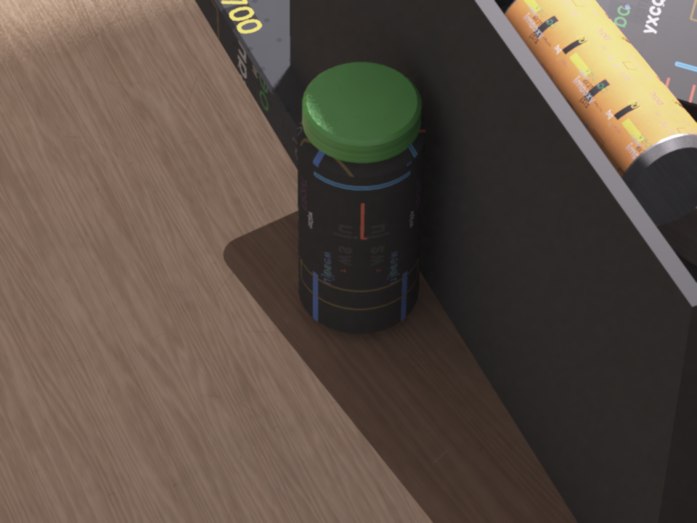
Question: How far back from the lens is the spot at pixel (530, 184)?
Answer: roughly 1186 mm

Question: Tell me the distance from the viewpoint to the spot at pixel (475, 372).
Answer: roughly 1325 mm

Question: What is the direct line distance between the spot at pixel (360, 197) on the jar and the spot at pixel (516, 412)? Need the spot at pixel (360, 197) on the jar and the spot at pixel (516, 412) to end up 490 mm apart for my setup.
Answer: roughly 133 mm

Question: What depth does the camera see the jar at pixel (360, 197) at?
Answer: roughly 1260 mm

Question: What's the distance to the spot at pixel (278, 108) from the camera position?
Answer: roughly 1452 mm

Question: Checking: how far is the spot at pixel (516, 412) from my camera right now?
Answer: roughly 1297 mm

